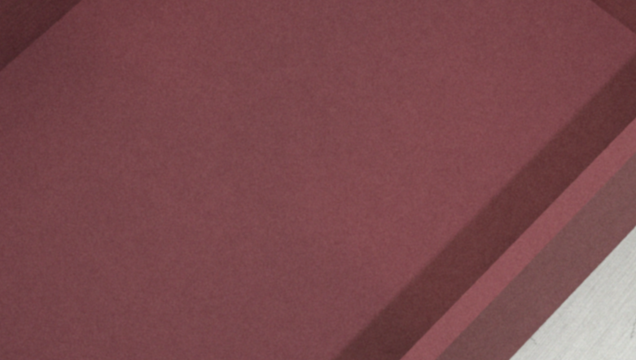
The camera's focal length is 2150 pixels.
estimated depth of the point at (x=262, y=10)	654 millimetres
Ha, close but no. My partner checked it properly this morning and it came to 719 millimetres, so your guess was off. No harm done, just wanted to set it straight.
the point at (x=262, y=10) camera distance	719 millimetres
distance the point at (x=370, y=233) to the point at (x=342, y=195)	16 millimetres
